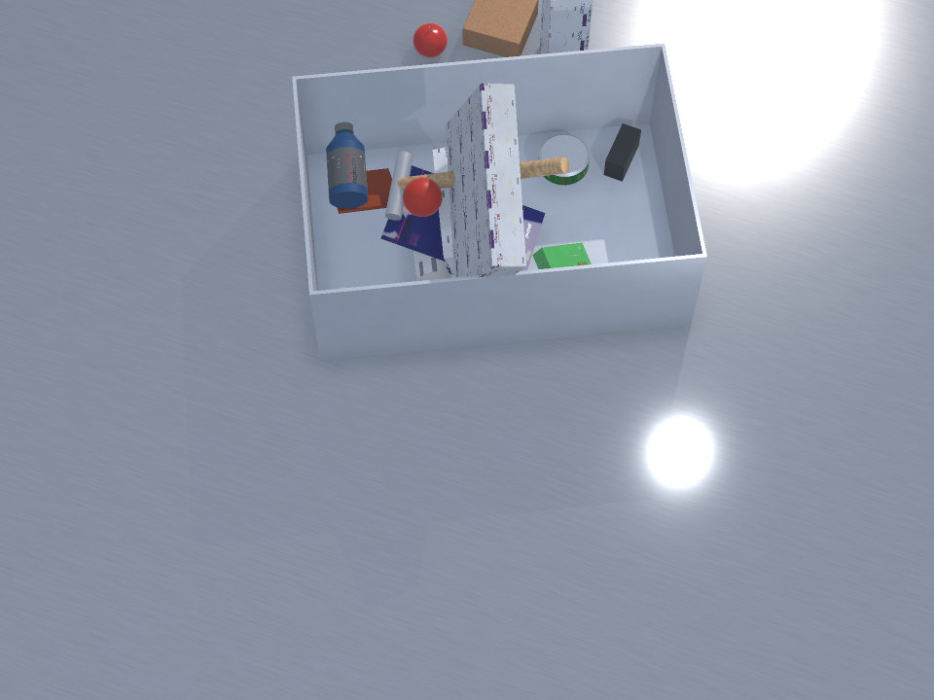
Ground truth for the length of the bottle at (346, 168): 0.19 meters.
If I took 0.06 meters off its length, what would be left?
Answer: 0.13 meters
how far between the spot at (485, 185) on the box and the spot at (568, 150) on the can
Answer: 0.54 meters
